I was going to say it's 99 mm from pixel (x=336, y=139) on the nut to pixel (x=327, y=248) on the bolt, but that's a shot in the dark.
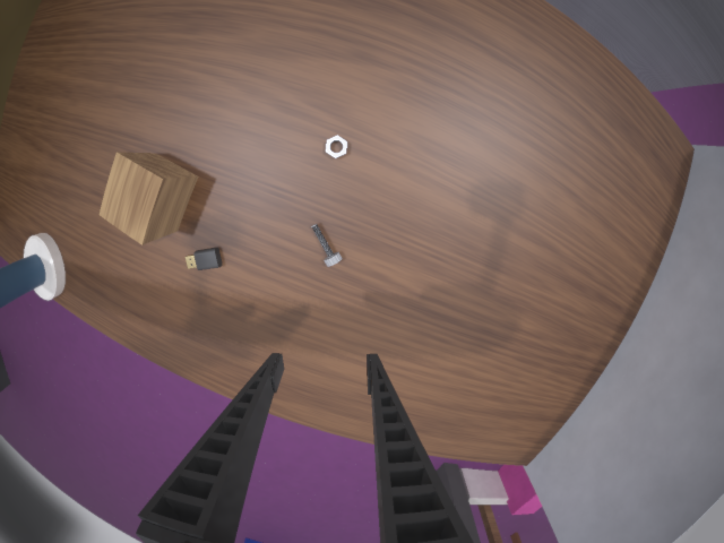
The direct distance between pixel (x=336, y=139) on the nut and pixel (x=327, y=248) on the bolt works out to 89 mm.
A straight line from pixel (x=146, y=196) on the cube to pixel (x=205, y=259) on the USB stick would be 83 mm long.
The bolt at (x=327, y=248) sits 254 mm from the camera.
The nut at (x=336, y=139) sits 228 mm from the camera.
